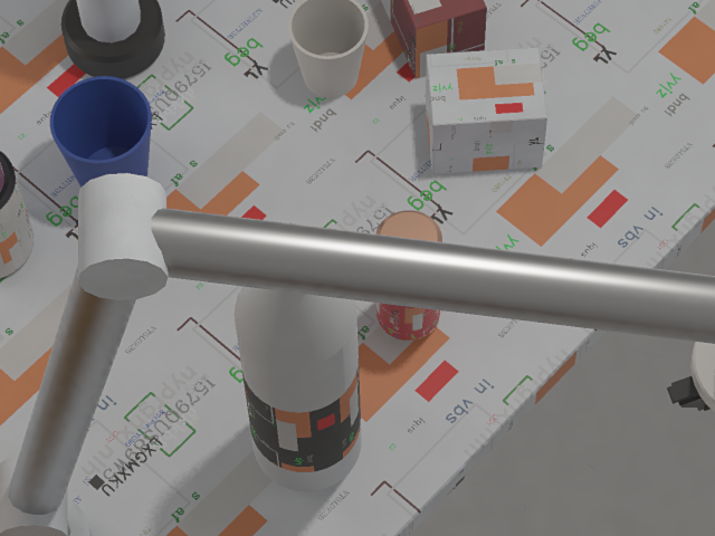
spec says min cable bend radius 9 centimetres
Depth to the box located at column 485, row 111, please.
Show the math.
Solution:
Real span ≈ 9.8 cm
Opposite edges: (427, 114), (545, 106)
Span in pixels = √((545 - 427)² + (114 - 106)²) = 118 px
Focal length ≈ 2240 px
Depth = focal length × real span / span in pixels = 2240 × 9.8 / 118 = 186.0 cm
